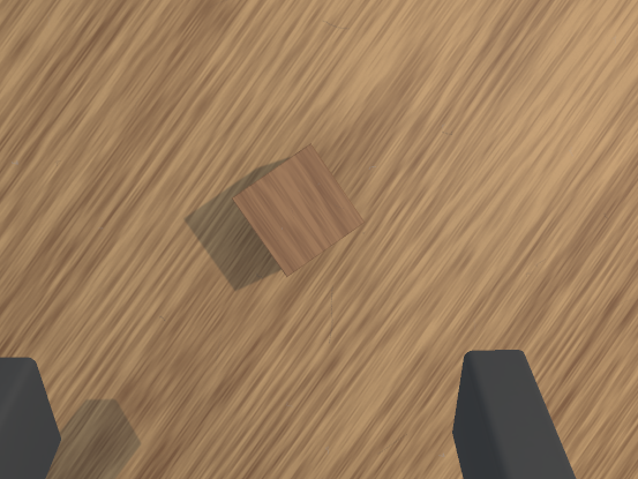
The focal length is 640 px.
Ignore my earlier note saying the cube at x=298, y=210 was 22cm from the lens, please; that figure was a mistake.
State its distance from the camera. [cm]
~20.7 centimetres
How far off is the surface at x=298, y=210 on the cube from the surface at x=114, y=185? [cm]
~7.2 centimetres
